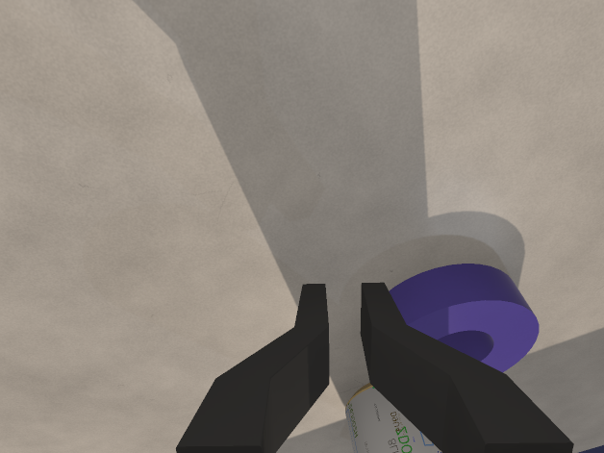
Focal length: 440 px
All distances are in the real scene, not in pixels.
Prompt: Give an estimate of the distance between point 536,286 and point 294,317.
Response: Straight line: 10.7 centimetres.

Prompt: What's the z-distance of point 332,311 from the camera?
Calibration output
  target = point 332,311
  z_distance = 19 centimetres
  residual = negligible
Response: 19 centimetres, going by the figure you gave.

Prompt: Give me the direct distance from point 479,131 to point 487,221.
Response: 4.2 centimetres

